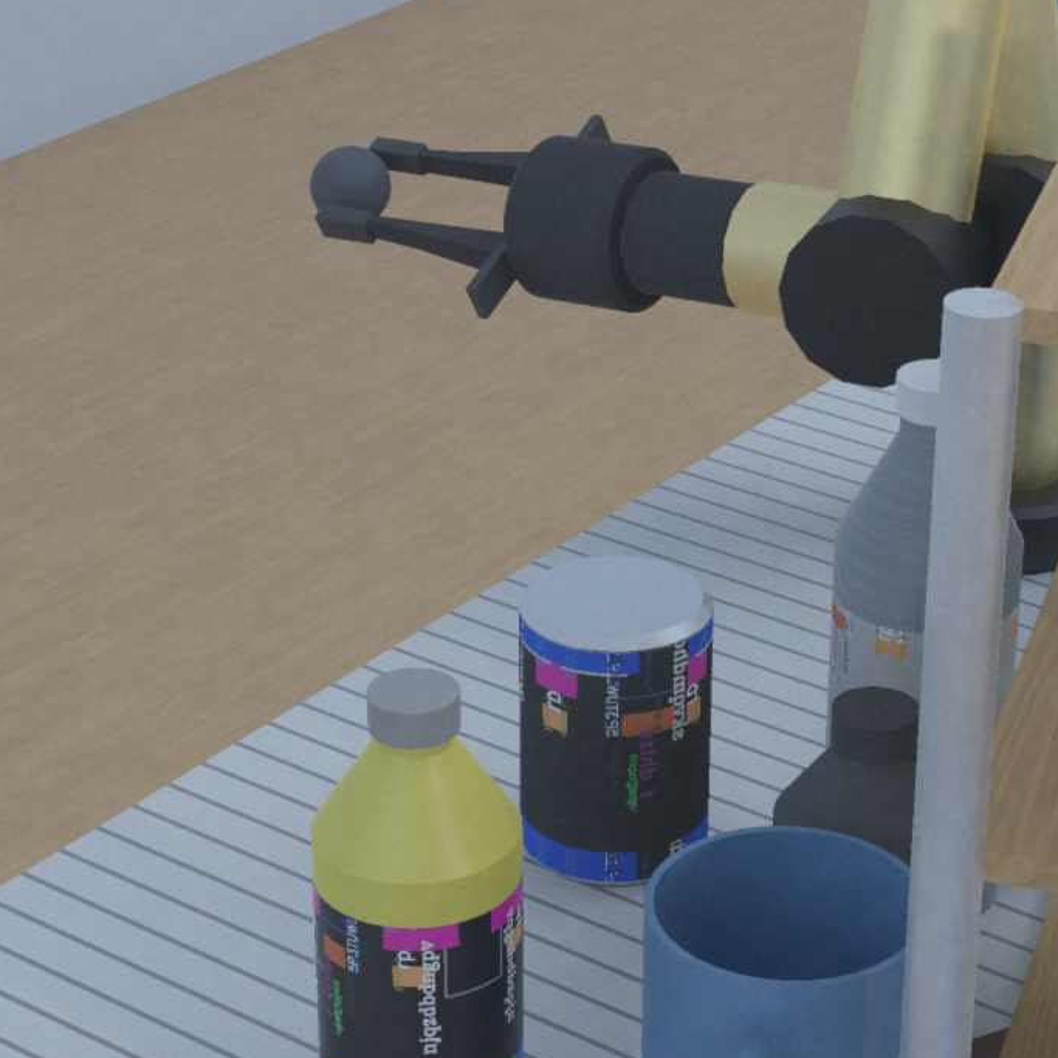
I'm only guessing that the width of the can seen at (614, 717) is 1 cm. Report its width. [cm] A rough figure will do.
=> 7 cm
